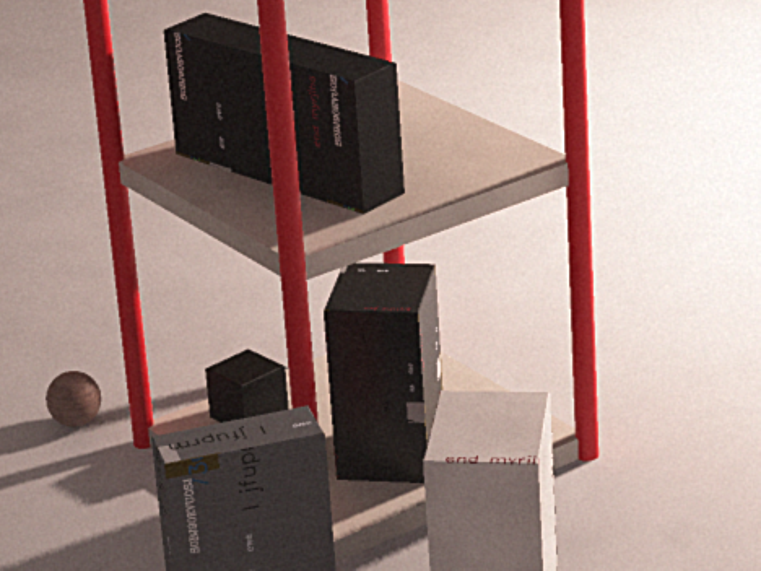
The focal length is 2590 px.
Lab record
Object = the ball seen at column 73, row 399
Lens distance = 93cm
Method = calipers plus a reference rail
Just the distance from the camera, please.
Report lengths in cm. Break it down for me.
Depth = 93.0 cm (as stated)
Answer: 93.0 cm
